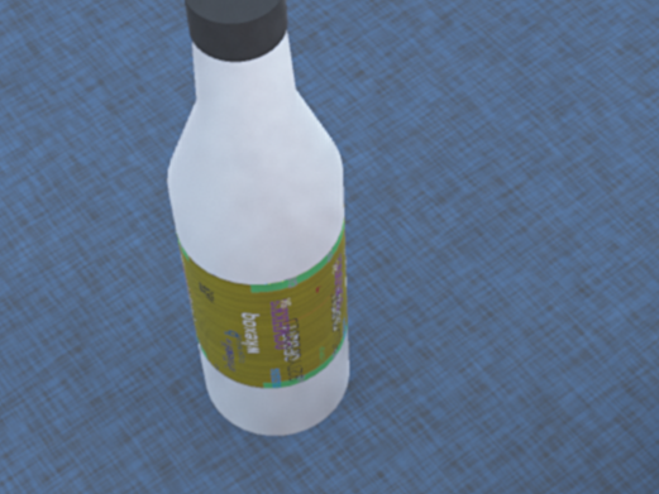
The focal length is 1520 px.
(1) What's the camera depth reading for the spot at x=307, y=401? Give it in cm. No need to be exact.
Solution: 60 cm
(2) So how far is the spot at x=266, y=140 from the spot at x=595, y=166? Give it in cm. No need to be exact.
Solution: 25 cm
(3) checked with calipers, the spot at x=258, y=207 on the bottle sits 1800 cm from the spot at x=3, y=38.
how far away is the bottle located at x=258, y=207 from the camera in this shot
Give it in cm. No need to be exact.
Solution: 49 cm
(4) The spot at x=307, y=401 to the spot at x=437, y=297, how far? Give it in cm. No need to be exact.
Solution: 8 cm
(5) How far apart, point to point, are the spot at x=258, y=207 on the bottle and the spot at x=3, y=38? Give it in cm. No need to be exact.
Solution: It looks closer to 30 cm, so I'd double-check that 1800 cm.
